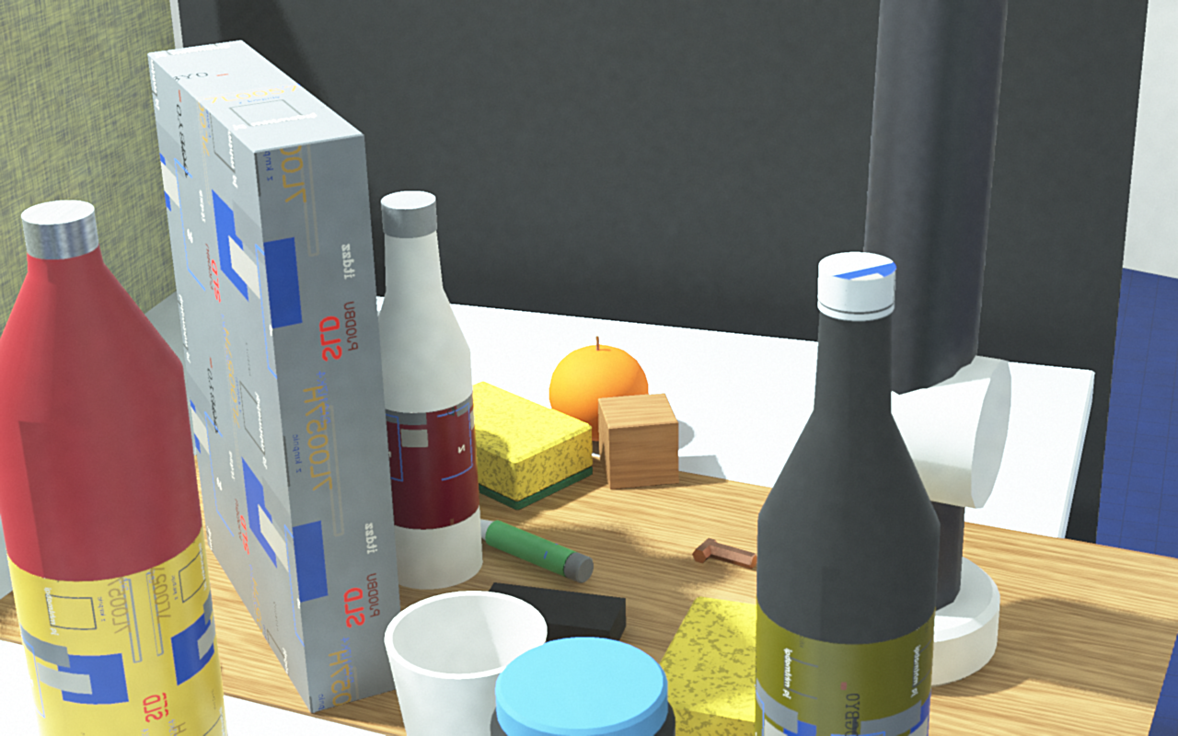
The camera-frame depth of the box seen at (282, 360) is 92.1 cm.
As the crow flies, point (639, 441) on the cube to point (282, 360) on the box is 34.7 cm.
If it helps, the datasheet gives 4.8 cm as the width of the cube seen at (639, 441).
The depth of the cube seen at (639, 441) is 115.7 cm.
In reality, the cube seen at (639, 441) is 4.8 cm wide.
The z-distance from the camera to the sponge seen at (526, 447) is 114.7 cm.
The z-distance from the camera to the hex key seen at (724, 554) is 108.2 cm.
